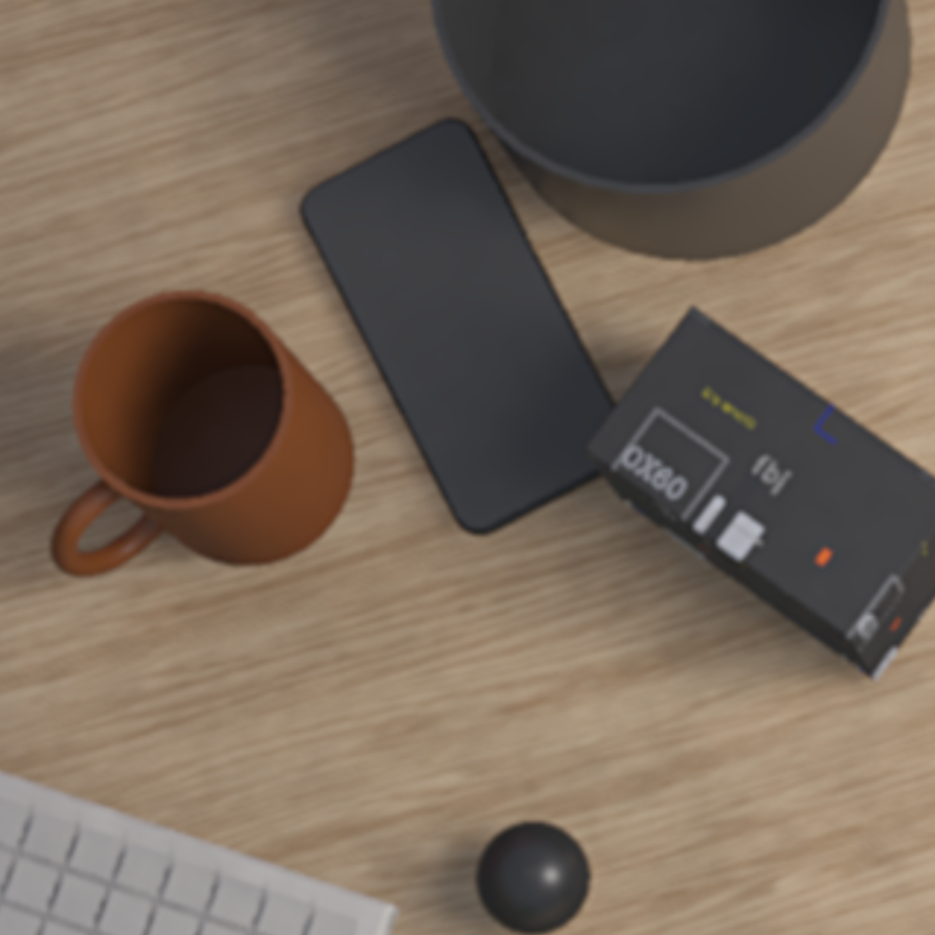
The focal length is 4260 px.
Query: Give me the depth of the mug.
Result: 1.62 metres
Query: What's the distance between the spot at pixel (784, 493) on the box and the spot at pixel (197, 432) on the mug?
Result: 0.25 metres
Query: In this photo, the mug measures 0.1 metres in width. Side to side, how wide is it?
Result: 0.1 metres
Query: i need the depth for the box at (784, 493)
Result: 1.47 metres
